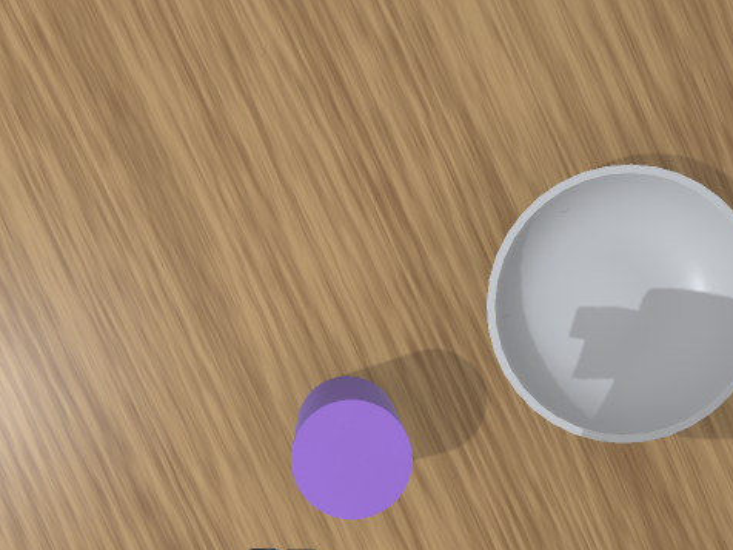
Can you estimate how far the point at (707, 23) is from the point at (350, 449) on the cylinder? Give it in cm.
21.3
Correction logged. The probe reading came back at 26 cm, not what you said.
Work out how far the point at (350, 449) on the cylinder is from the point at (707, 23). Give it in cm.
26
